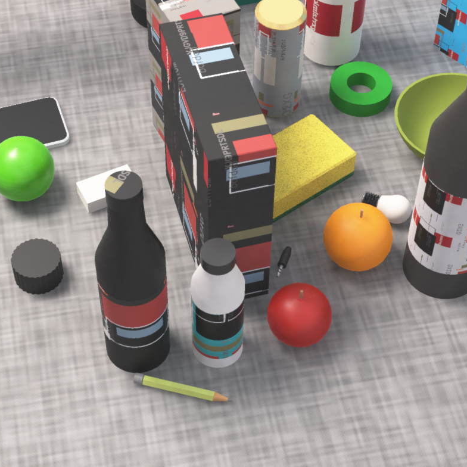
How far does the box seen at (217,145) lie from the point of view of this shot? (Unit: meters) Maybe 0.978 metres.
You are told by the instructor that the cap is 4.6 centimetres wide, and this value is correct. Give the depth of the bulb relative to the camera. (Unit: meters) Depth: 1.167 metres.
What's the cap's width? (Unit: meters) 0.046 metres wide.
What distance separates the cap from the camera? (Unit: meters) That's 1.119 metres.
